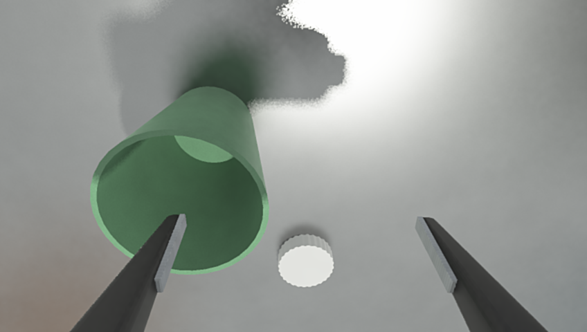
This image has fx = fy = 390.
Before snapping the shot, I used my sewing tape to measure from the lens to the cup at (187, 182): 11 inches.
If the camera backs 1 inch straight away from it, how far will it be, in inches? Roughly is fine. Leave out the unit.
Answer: 12
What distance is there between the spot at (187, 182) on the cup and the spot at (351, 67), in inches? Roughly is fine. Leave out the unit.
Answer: 6
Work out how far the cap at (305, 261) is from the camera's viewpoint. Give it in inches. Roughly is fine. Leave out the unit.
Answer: 14
